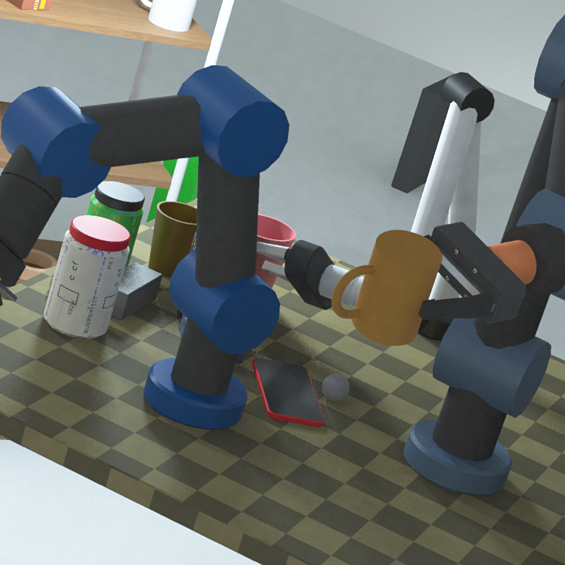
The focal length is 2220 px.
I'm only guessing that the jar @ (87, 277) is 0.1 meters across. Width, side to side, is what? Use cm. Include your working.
Distance from the camera: about 282.9 cm
Edges: (56, 268), (119, 286)
Size in the image = sqrt((119 - 56)^2 + (286 - 268)^2) = 66 px
Physical size = distance from the camera * size in the image / focal length = 282.9 * 66 / 2220 = 8.4 cm
